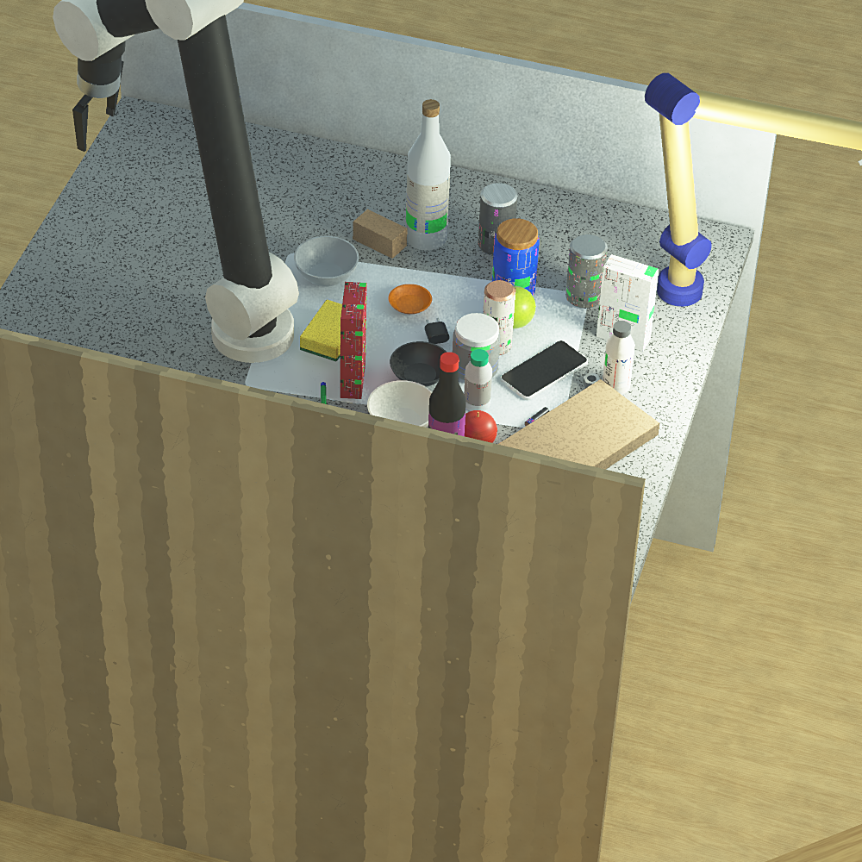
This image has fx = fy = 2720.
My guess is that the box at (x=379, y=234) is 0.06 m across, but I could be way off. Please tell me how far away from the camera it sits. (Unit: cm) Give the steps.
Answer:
Physical span ≈ 5.9 cm
Endpoints: (372, 249), (386, 219)
Span in the image = √((386 − 372)² + (249 − 219)²) = 33 px
Distance from the camera = focal length × physical span ÷ span in the image = 2720 × 5.9 ÷ 33 = 486.3 cm
